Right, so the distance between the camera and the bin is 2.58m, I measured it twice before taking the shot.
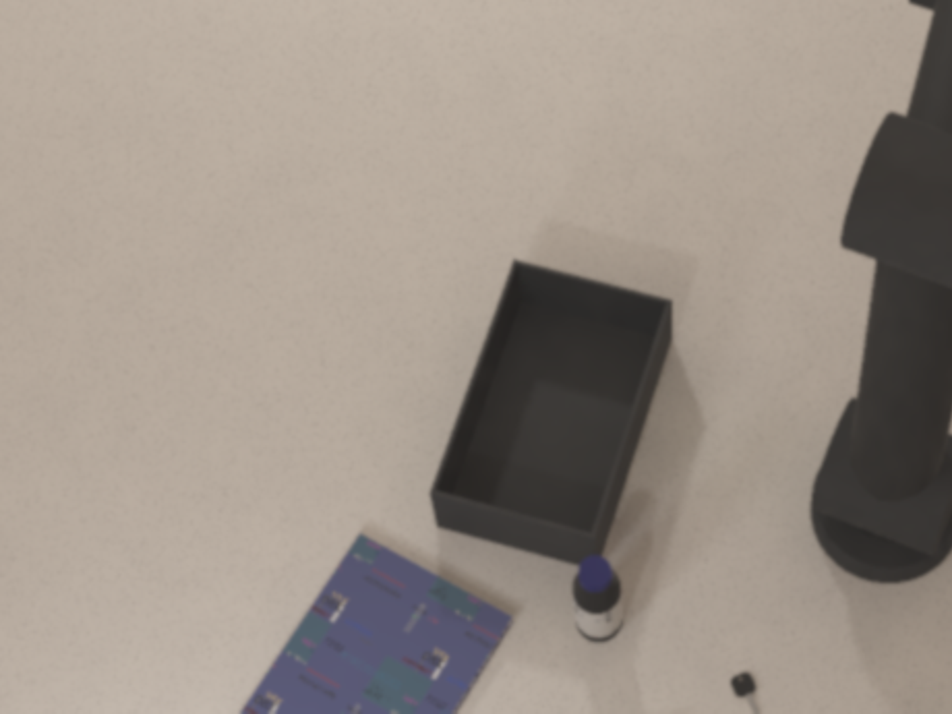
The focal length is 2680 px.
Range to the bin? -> 2.58m
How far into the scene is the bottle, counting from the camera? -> approximately 2.39m
